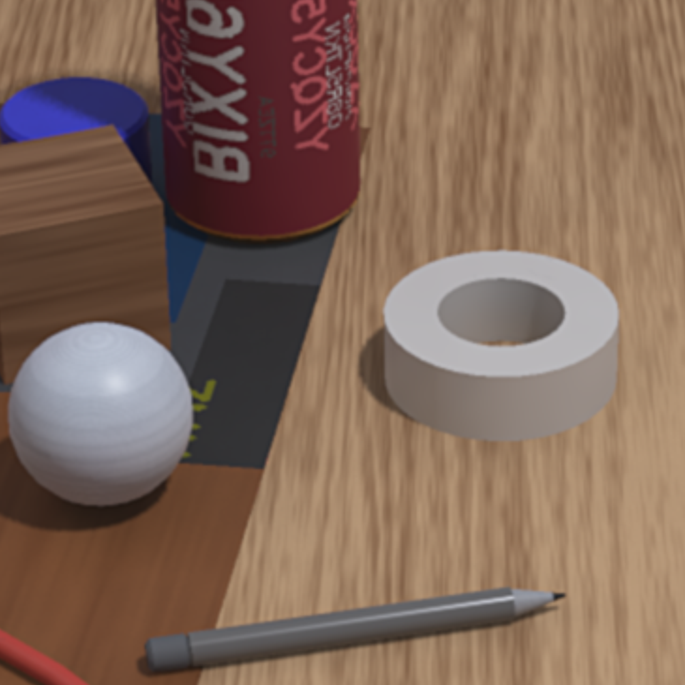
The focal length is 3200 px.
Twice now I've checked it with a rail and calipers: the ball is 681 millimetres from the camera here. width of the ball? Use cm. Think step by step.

Depth = 68.1 cm (your figure)
Edge pixels: (8, 413), (190, 413)
Size in pixels = 190 - 8 = 182 px
Physical size = depth * size in pixels / focal length = 68.1 * 182 / 3200 = 3.9 cm
